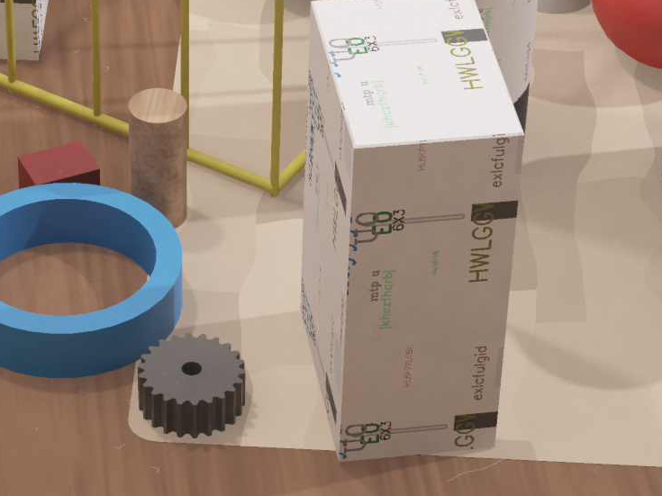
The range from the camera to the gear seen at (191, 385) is 113.2 cm.
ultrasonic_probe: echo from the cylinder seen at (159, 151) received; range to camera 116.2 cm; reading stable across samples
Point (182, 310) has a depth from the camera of 115.1 cm.
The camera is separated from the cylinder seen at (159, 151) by 116.2 cm.
